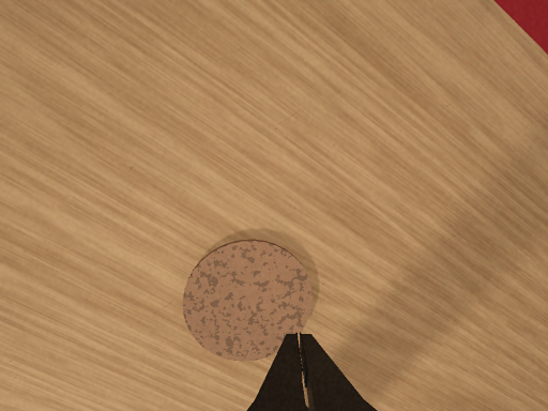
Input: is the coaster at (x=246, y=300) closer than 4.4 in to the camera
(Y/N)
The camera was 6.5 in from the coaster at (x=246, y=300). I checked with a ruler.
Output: N.
